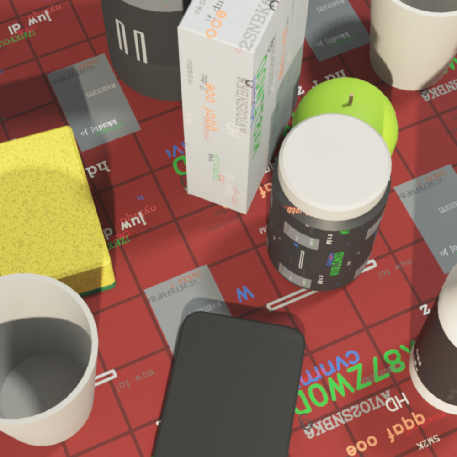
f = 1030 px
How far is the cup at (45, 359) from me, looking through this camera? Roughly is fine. That's 0.6 m.
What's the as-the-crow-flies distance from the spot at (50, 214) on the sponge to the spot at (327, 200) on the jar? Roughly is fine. They're about 0.17 m apart.
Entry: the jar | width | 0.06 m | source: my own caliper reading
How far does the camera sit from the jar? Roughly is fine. That's 0.51 m.
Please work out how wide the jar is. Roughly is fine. I'll go with the given 0.06 m.
